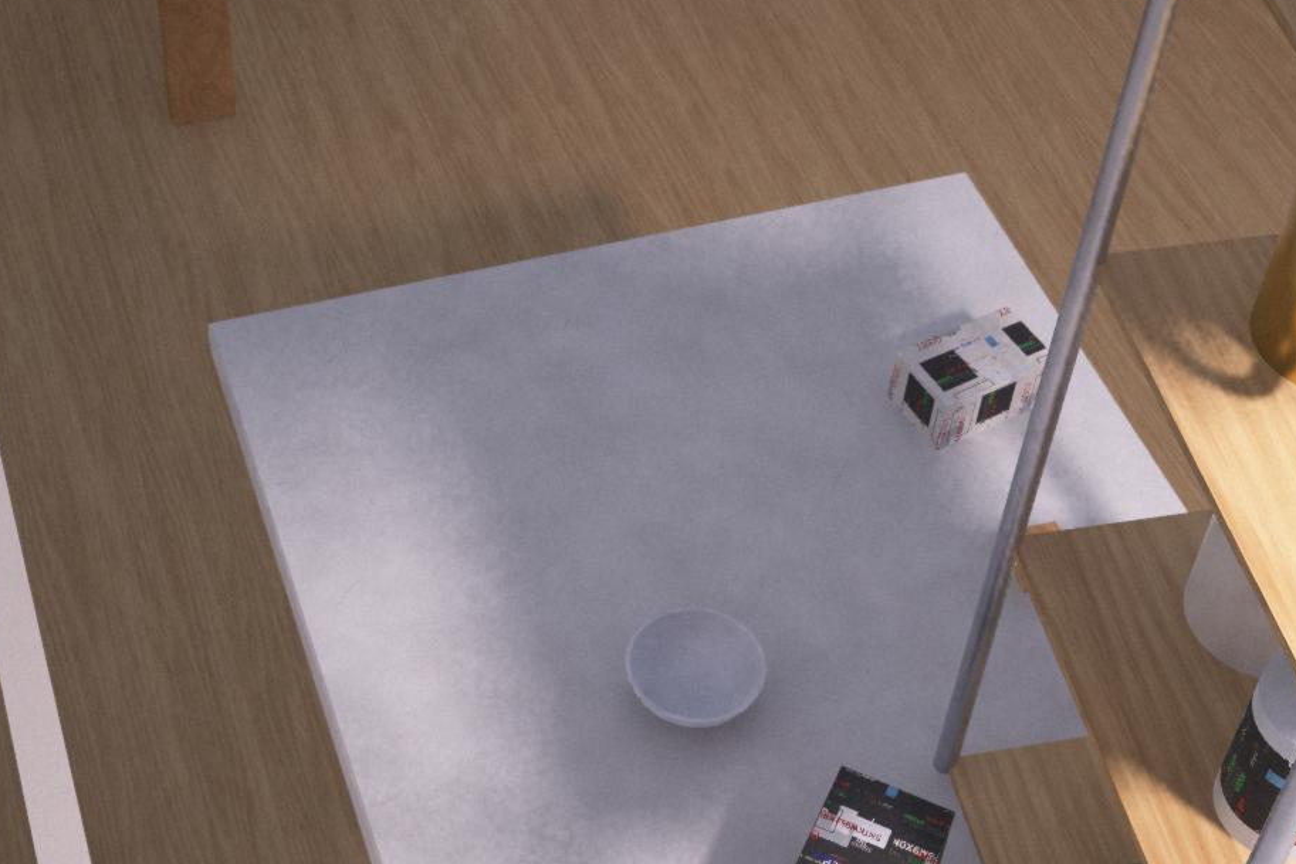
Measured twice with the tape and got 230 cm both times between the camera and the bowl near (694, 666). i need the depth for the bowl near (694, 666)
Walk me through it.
Depth = 230.0 cm (from the question)
So the depth is 230.0 cm.
